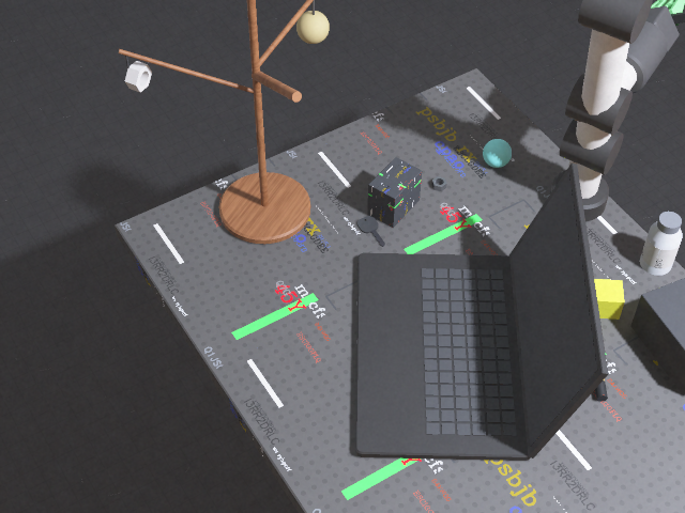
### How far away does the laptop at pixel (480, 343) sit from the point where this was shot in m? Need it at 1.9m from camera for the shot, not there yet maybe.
1.53m.

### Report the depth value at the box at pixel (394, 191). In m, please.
1.63m.

